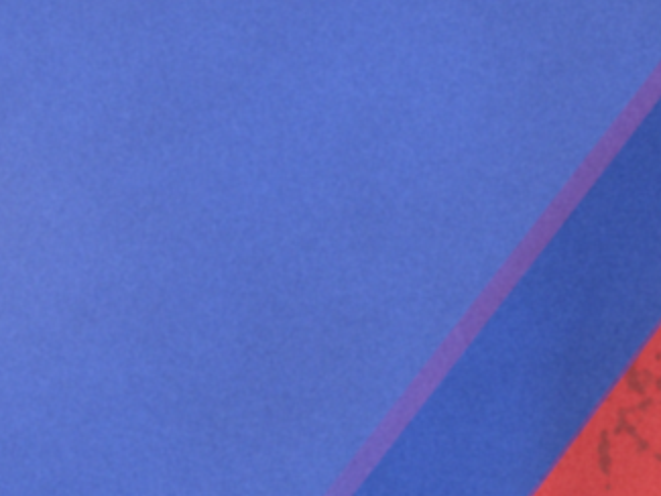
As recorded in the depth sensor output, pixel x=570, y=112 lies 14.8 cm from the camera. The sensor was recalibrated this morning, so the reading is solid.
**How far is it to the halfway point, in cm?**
7.4 cm

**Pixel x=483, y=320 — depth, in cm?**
Approx. 15.4 cm

